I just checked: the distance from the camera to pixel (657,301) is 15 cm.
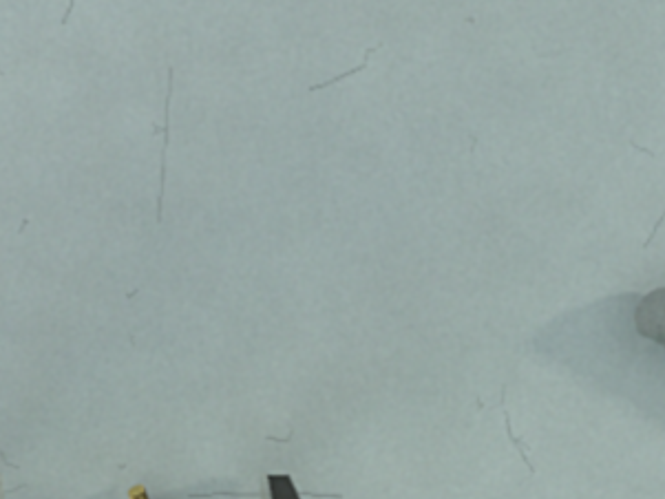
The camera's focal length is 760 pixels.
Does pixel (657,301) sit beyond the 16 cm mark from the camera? Nope.
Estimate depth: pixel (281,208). About 13.8 cm.
